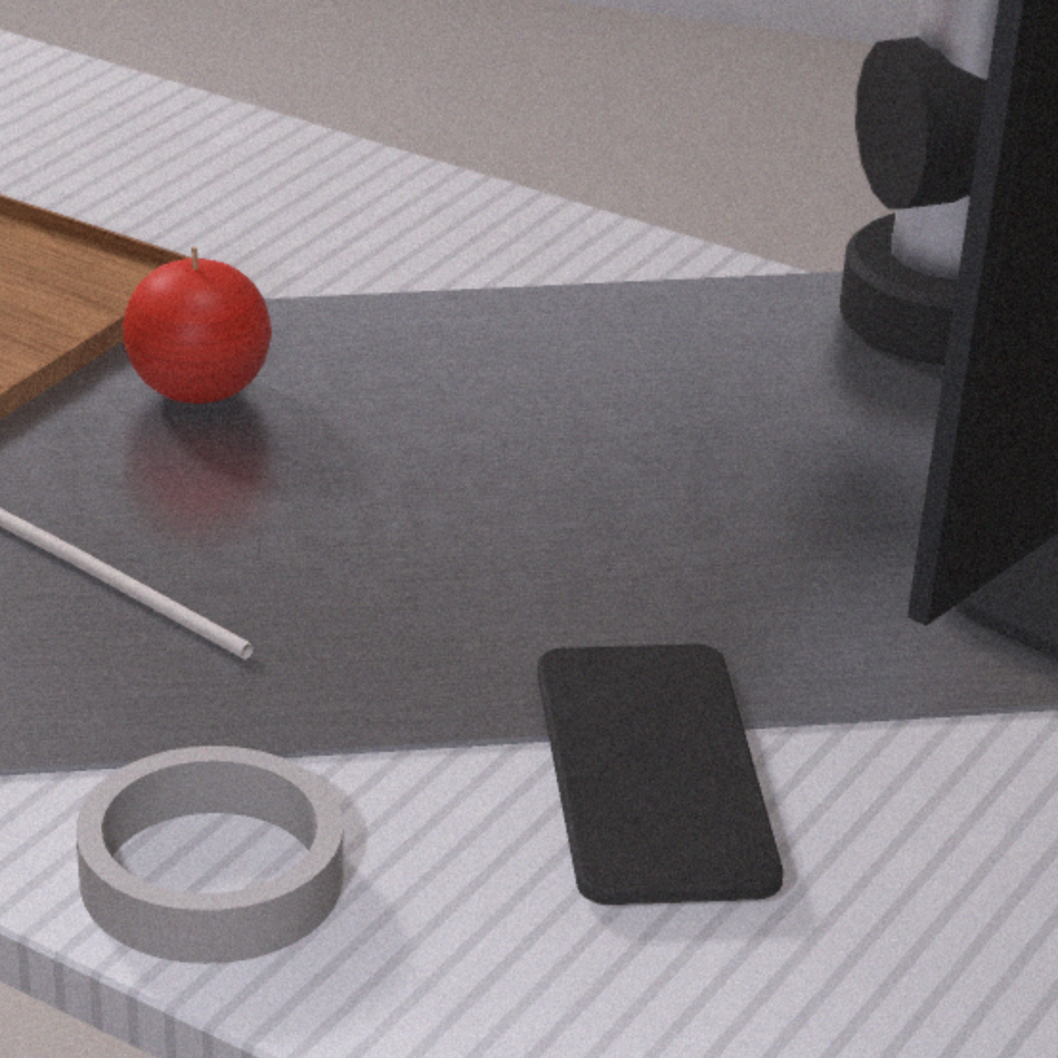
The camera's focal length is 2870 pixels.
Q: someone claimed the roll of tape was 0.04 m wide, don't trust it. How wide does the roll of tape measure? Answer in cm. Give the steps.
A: Distance from the camera ≈ 99.7 cm
Opposite edges: (77, 855), (341, 855)
Size in the image = 341 - 77 = 264 px
Real size = distance from the camera × size in the image / focal length = 99.7 × 264 / 2870 = 9.2 cm
